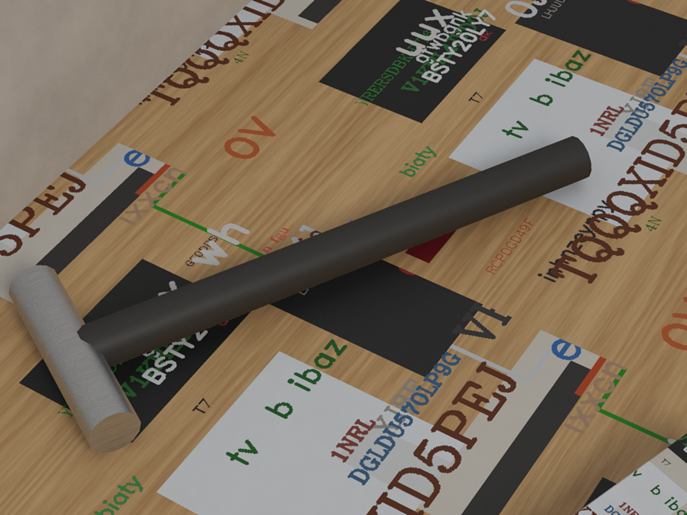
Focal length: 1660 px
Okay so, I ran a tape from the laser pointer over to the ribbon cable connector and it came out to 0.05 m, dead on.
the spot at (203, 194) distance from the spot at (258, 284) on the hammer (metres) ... 0.1
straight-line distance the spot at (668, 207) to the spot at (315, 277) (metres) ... 0.2
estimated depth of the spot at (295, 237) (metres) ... 0.9
